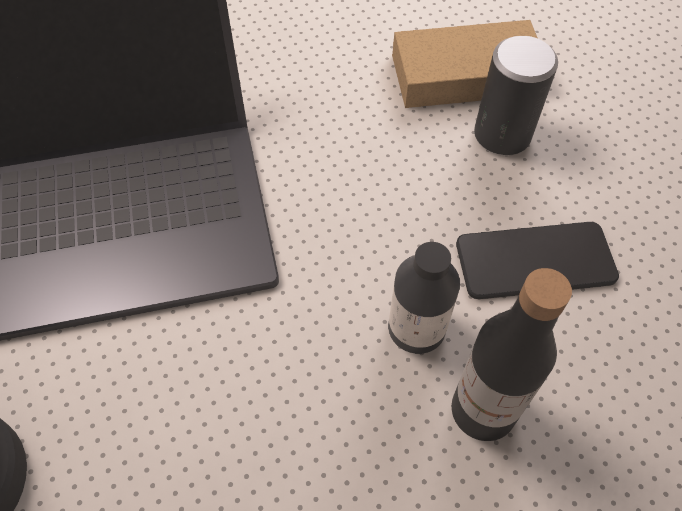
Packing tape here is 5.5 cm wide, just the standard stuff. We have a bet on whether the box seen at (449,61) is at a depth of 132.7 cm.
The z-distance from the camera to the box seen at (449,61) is 83.6 cm.
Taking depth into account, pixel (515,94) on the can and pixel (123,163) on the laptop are 42.4 cm apart.
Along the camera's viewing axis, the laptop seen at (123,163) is 78.7 cm out.
